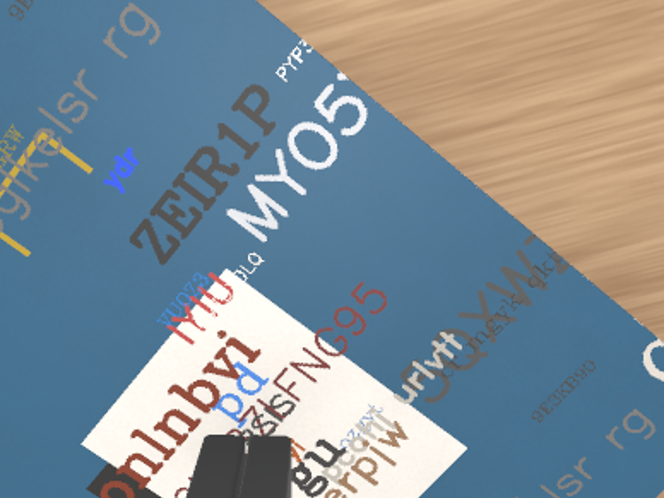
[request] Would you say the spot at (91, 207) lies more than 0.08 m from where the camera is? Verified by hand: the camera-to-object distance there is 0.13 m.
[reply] yes
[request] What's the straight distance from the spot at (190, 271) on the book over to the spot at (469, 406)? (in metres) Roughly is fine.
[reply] Straight line: 0.07 m.
